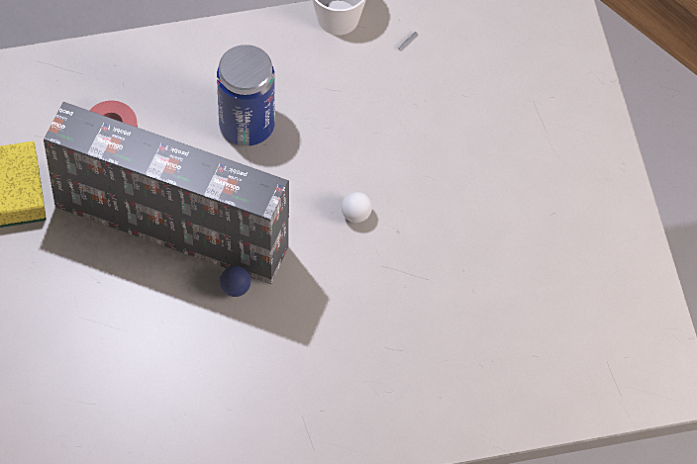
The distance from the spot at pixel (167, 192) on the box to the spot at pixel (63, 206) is 0.21 m.
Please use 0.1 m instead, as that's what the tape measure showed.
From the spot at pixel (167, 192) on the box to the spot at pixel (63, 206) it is 0.1 m.
